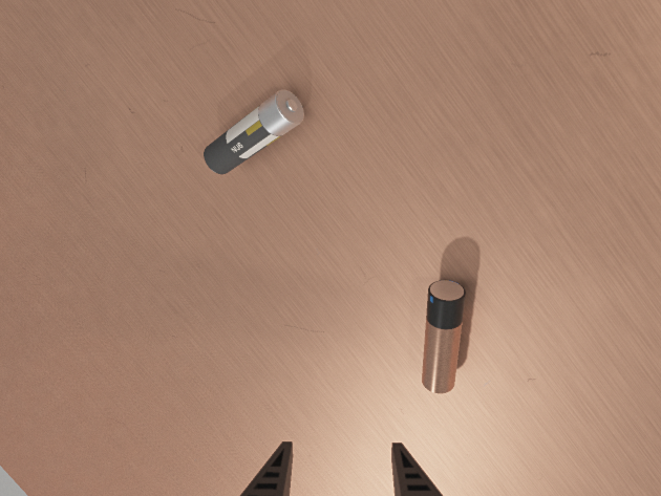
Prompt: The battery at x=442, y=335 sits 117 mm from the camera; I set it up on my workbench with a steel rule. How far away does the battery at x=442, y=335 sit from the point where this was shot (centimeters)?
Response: 11.7 cm.

